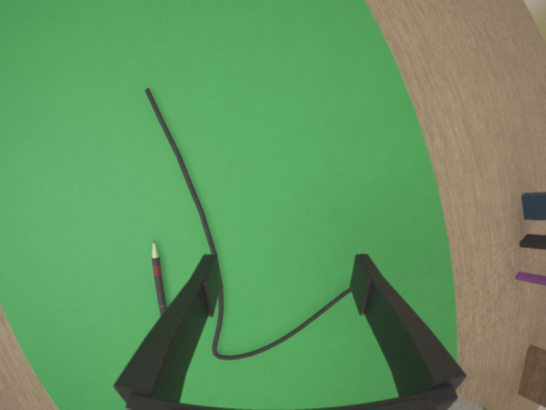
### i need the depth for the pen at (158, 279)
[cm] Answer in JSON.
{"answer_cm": 25.4}

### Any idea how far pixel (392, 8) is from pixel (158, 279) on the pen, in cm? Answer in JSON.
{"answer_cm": 172.4}

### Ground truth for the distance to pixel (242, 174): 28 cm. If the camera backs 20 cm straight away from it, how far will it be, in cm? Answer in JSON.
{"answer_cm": 48}

